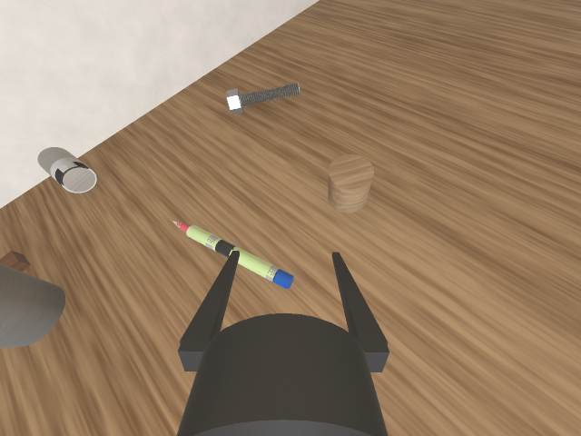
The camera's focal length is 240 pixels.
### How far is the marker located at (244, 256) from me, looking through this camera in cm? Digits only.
21

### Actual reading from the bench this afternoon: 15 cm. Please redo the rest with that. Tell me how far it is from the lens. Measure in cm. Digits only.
15

